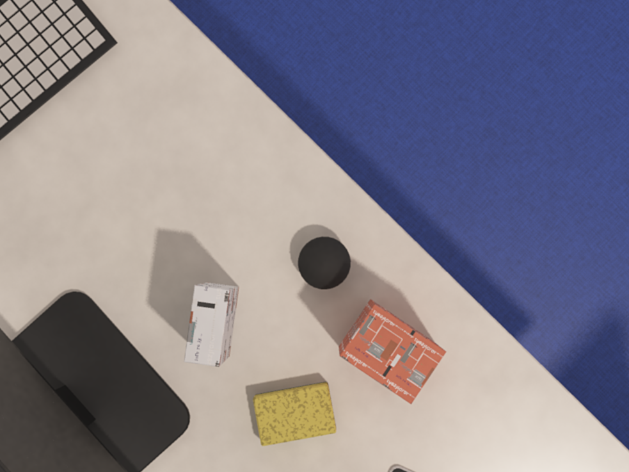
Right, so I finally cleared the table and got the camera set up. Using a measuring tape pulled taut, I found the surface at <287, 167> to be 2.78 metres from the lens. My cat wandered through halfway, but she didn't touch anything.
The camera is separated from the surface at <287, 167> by 2.78 metres.
